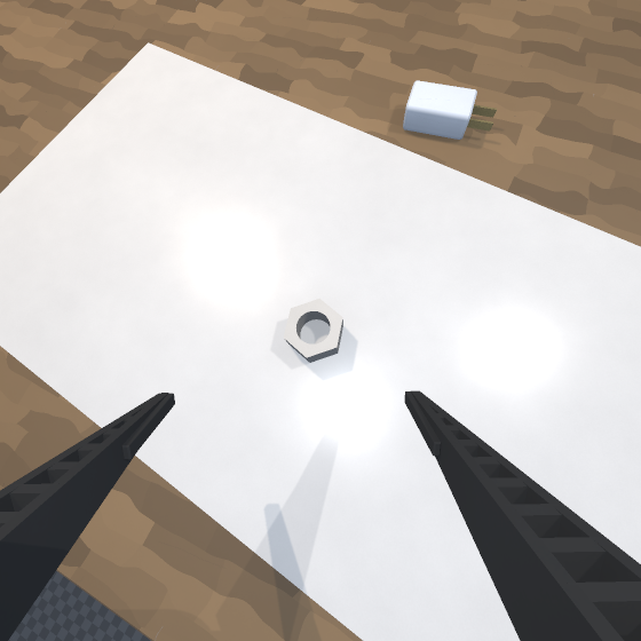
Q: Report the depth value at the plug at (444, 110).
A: 9.2 in
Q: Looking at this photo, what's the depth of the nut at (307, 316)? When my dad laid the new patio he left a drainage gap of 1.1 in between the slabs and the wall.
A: 8.2 in
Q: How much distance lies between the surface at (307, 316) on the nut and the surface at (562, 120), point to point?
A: 9.4 in
